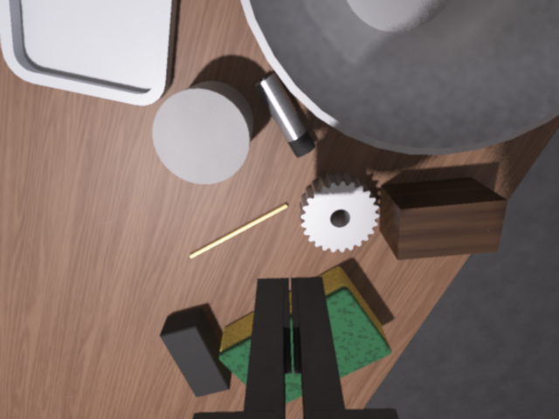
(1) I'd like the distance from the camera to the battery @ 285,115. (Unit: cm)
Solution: The depth of the battery @ 285,115 is 20.7 centimetres.
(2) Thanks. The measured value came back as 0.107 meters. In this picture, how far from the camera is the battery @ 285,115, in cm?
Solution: The battery @ 285,115 has a depth from the camera of 10.7 centimetres.
